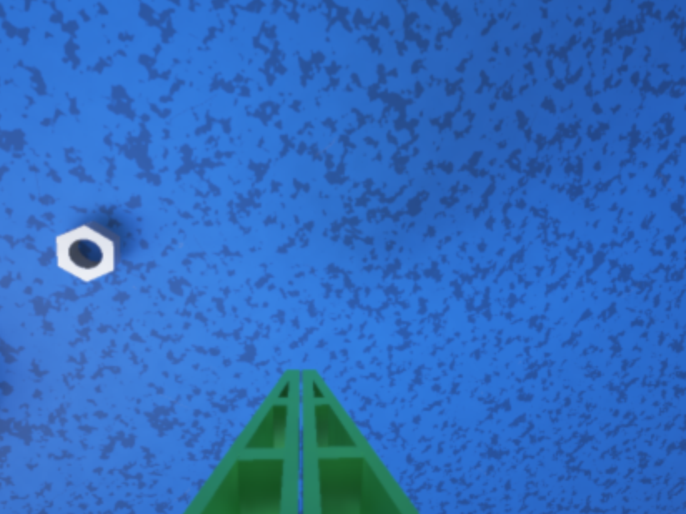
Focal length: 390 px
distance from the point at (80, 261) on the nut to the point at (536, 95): 17.2 cm
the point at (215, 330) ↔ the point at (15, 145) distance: 8.6 cm
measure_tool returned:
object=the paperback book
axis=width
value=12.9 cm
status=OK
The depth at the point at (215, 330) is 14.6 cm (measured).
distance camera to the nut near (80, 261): 12.3 cm
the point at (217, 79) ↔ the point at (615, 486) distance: 29.9 cm
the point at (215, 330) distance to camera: 14.6 cm
